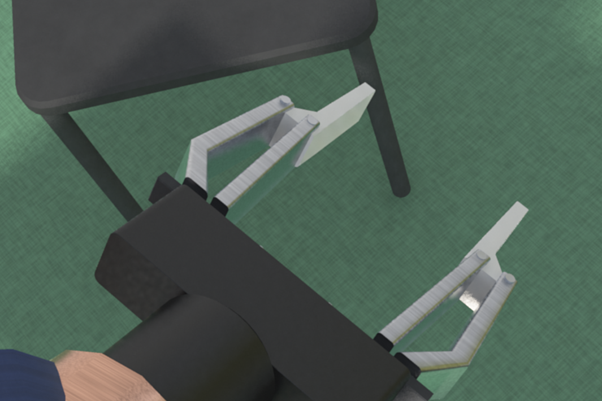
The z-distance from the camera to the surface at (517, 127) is 1816 mm.
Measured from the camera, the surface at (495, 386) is 1661 mm away.
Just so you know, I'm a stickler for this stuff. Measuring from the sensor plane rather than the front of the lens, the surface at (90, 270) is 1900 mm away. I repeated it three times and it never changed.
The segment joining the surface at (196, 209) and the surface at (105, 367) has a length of 103 mm.
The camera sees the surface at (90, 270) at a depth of 1900 mm.
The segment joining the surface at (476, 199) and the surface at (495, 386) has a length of 289 mm.
